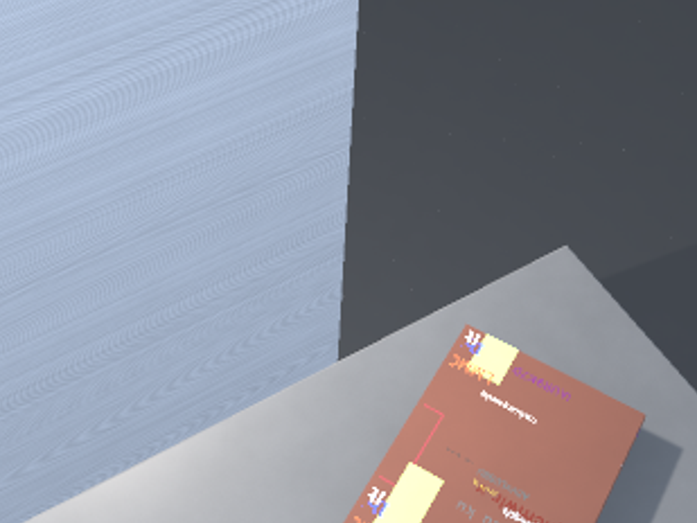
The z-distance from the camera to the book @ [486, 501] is 0.433 metres.
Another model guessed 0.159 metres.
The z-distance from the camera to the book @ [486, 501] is 0.433 metres.
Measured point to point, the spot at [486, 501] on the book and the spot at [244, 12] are 0.423 metres apart.
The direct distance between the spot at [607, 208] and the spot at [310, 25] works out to 1.01 metres.
